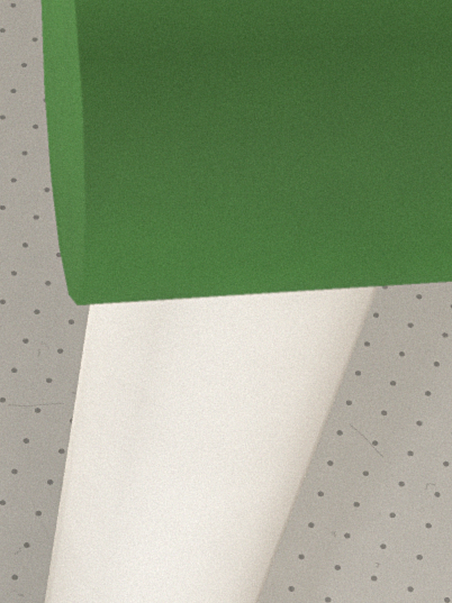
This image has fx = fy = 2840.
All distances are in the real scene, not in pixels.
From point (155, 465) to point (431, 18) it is 16.2 cm.
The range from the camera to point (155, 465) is 58.9 cm.
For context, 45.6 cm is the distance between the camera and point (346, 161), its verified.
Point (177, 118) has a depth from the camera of 44.9 cm.
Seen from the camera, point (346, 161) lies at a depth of 45.6 cm.
